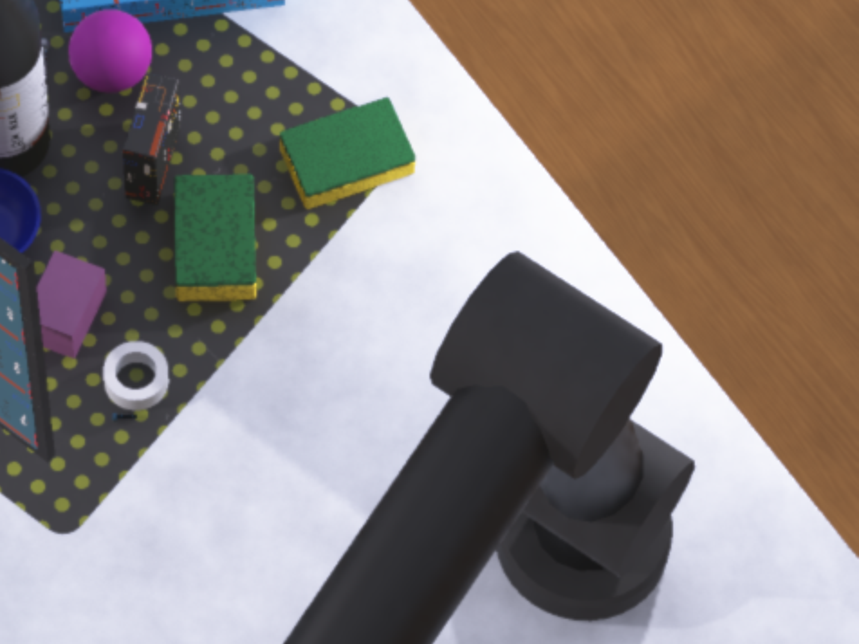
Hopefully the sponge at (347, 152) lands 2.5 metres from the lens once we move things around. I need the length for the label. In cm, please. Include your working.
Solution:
Depth ≈ 292.9 cm
Edge pixels: (291, 171), (404, 133)
Size in pixels = √((404 - 291)² + (171 - 133)²) = 119 px
Focal length ≈ 3710 px
True size = depth × size in pixels / focal length = 292.9 × 119 / 3710 = 9.4 cm
